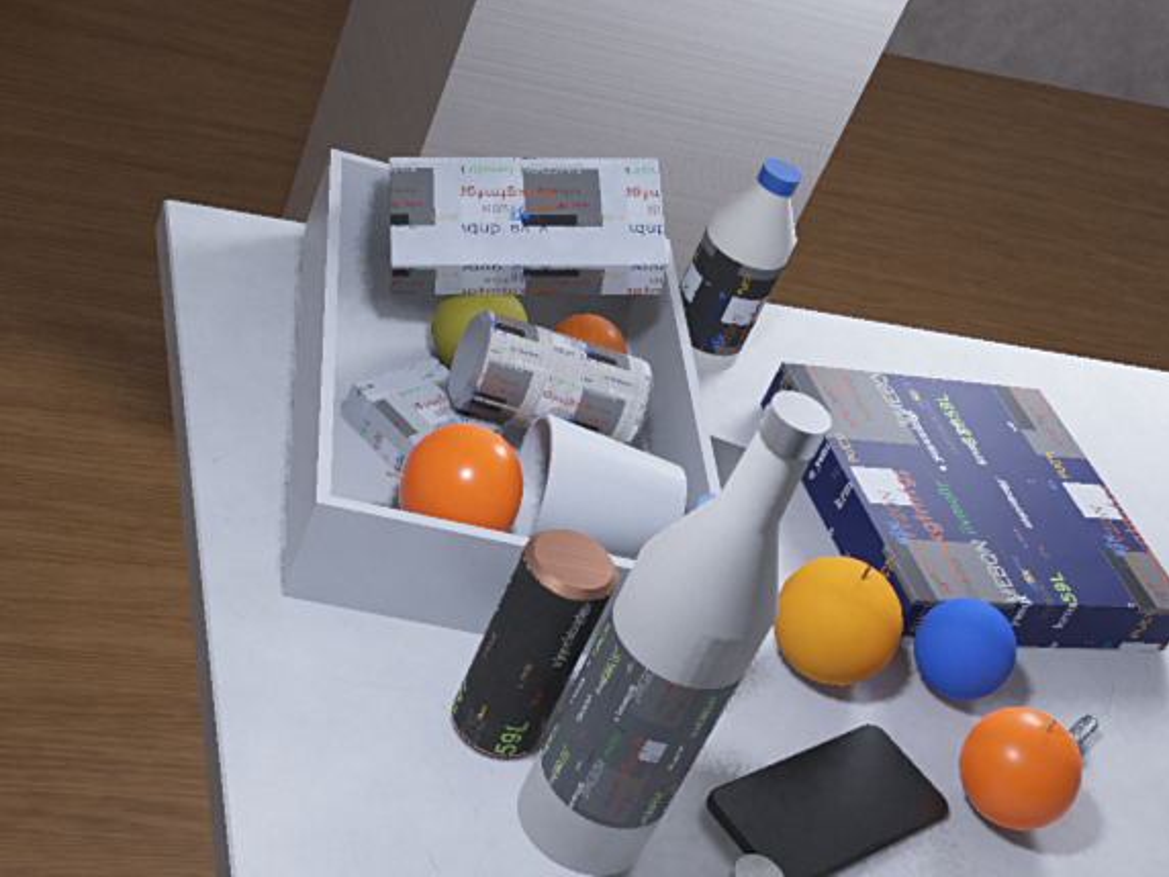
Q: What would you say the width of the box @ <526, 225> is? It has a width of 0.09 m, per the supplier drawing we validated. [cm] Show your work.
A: Real size = 9.0 cm (from the question)
Answer: 9.0 cm
